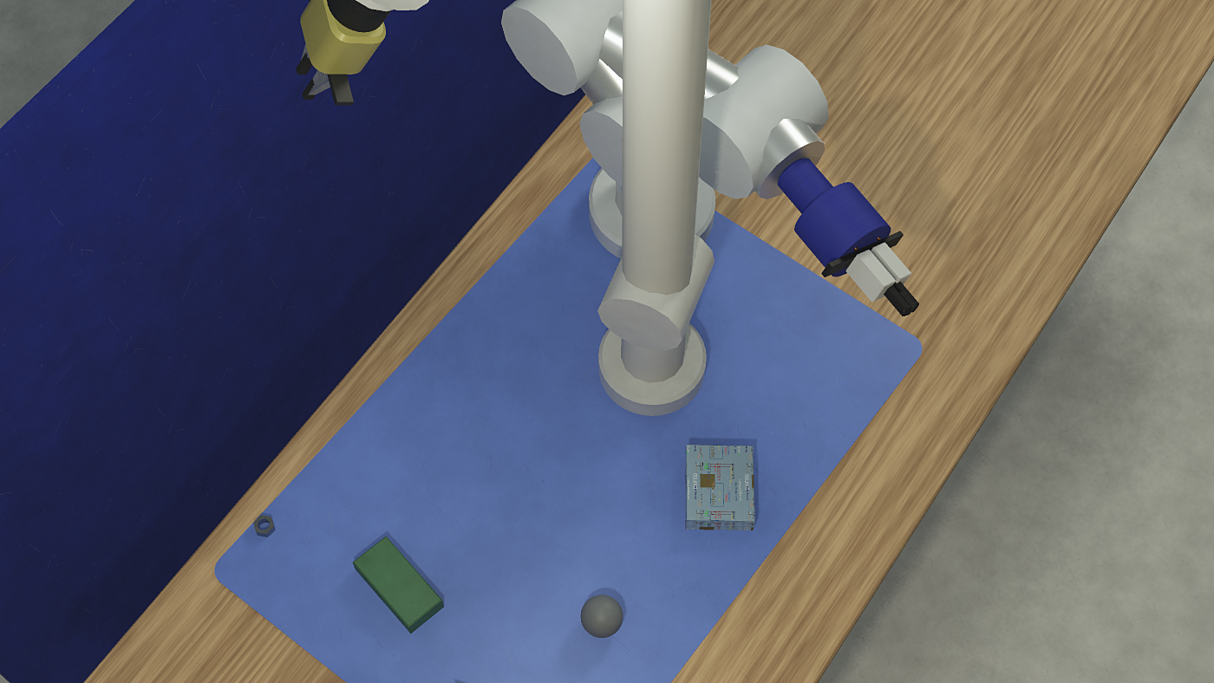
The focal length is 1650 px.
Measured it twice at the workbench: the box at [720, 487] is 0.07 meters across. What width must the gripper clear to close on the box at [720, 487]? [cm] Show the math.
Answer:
Real size = 7.0 cm, as given
There's nothing to calculate: the width is 7.0 cm.
